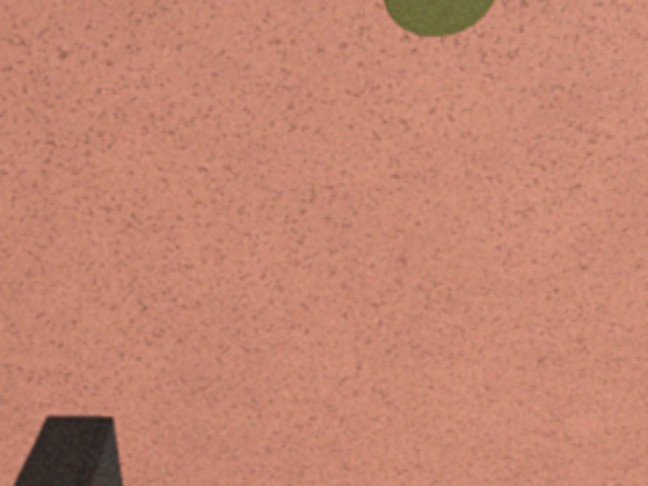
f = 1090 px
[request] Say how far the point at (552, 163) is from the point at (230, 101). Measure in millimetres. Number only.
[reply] 165
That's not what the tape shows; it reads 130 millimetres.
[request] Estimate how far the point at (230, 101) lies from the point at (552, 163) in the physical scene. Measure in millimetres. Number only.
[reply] 130
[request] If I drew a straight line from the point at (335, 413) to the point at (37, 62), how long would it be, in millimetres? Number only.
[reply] 242
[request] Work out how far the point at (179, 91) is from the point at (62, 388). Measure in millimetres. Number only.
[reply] 182
